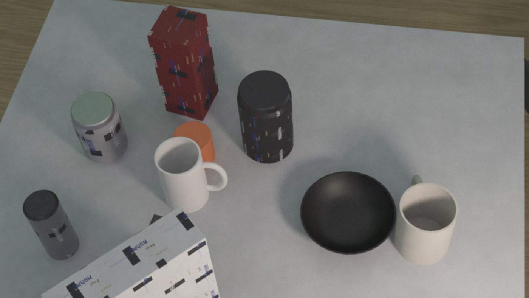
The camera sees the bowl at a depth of 130 cm.
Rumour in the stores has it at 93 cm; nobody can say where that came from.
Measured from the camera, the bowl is 130 cm away.
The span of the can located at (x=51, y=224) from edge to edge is 5 cm.
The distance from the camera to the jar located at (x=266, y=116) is 126 cm.
